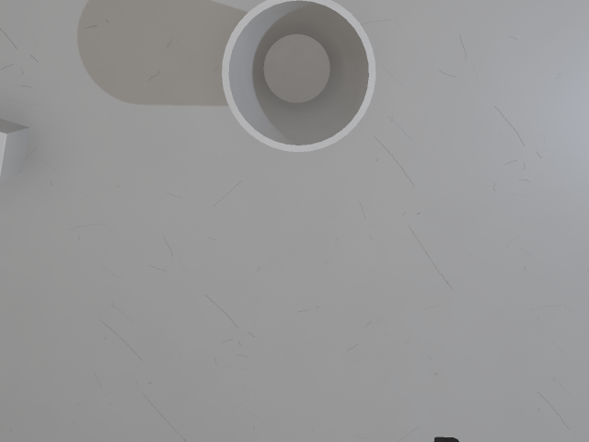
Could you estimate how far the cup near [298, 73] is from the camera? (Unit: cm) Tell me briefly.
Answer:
About 34 centimetres from the camera.
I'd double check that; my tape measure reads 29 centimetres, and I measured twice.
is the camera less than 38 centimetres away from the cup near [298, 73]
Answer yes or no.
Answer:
yes
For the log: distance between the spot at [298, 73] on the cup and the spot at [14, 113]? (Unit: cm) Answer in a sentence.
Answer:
It comes to 15 centimetres.
